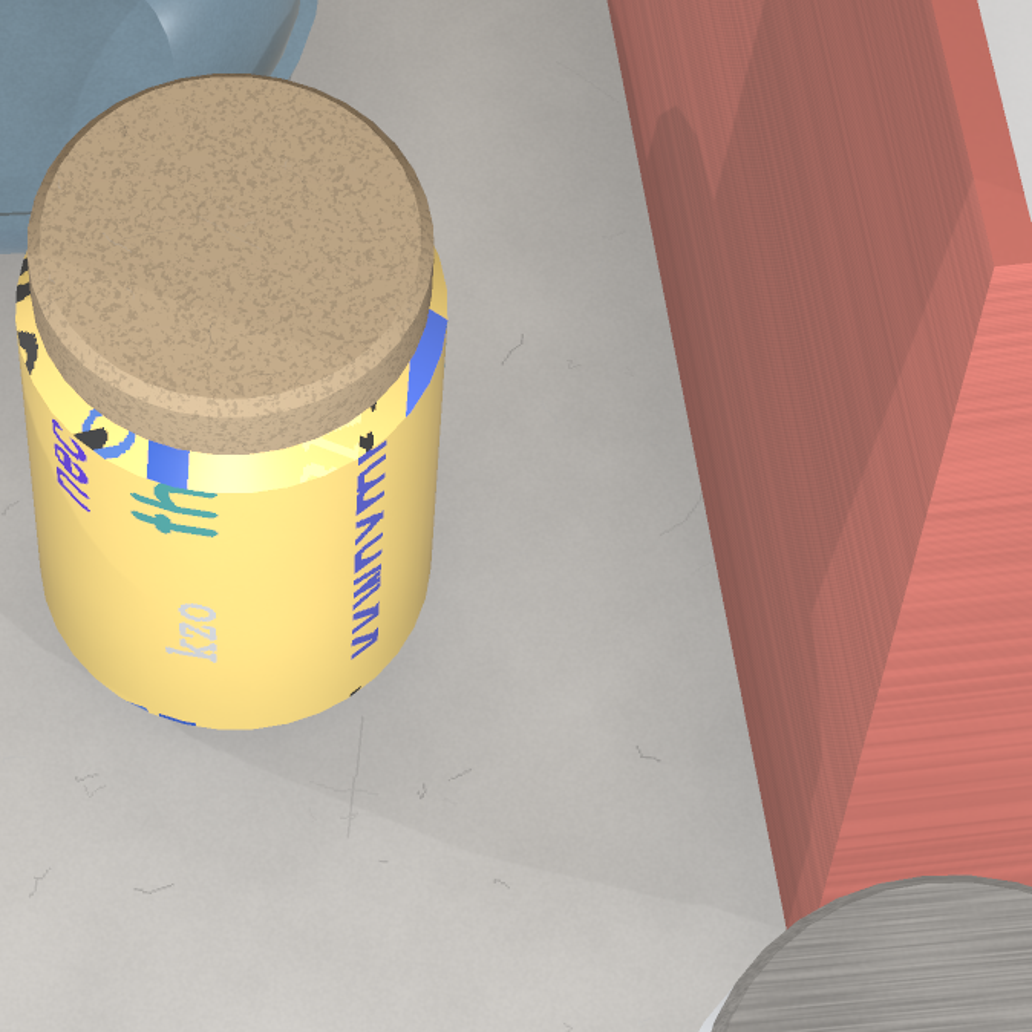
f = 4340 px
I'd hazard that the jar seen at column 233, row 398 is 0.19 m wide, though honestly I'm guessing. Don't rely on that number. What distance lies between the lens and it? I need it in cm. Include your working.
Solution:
True size ≈ 6.4 cm
Endpoints: (23, 401), (441, 401)
Size in the image = 441 - 23 = 418 px
Distance = focal length · true size / size in the image = 4340 · 6.4 / 418 = 66.4 cm
